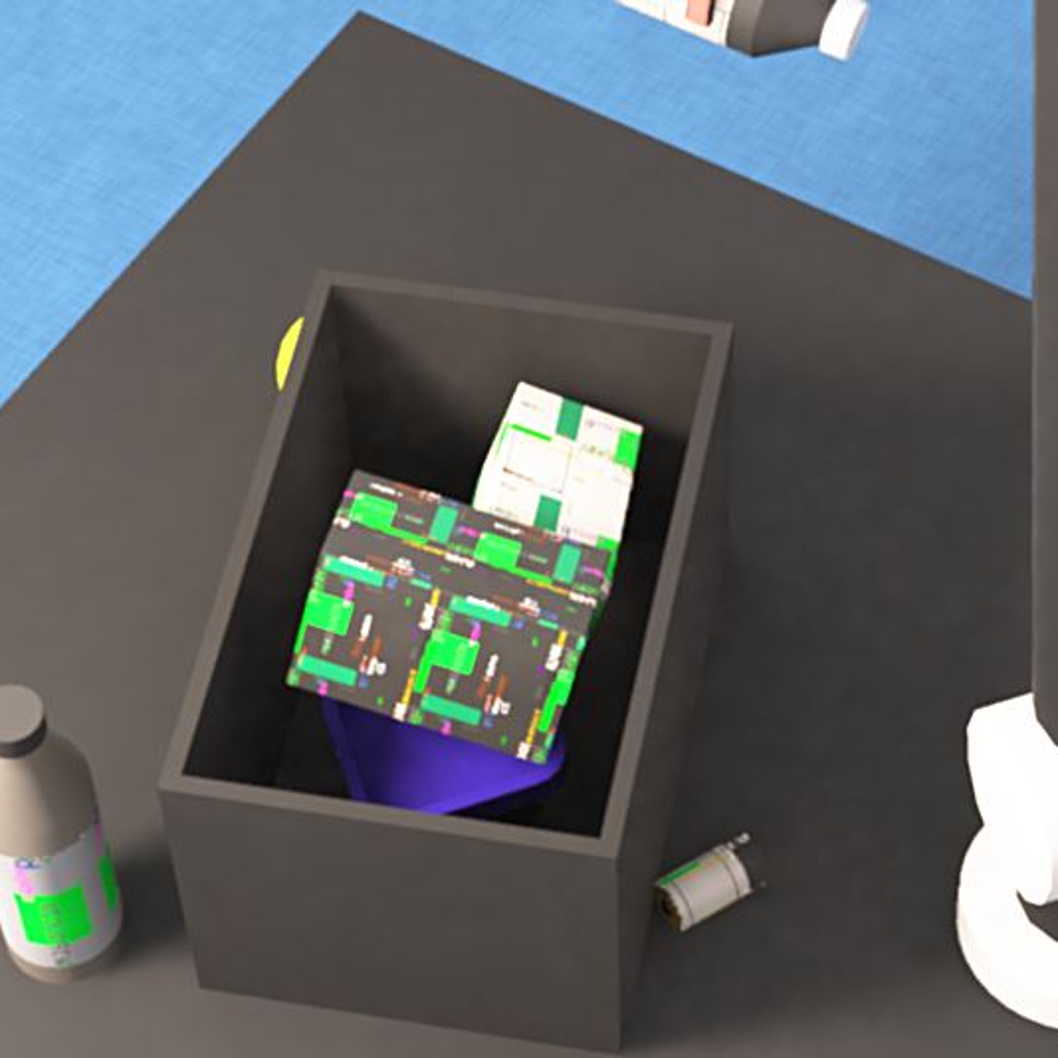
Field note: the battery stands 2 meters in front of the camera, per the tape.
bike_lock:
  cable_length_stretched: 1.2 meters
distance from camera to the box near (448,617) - 1.86 meters
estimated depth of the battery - 2 meters
